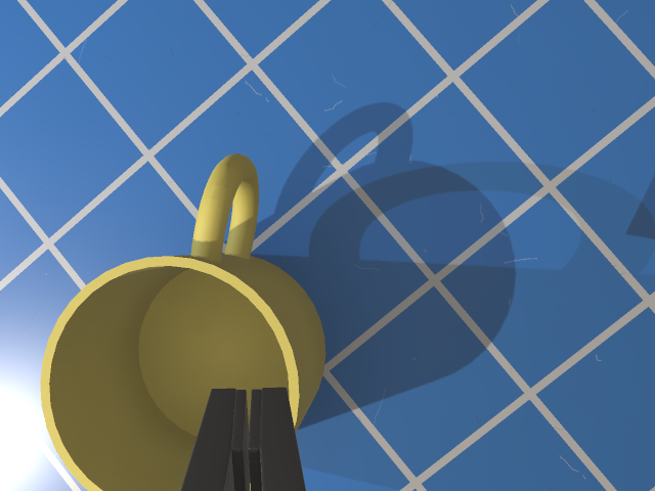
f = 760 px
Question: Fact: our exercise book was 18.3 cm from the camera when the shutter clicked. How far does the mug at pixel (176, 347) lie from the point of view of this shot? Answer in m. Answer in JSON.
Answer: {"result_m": 0.315}

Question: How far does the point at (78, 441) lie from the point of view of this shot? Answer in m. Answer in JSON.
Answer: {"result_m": 0.242}

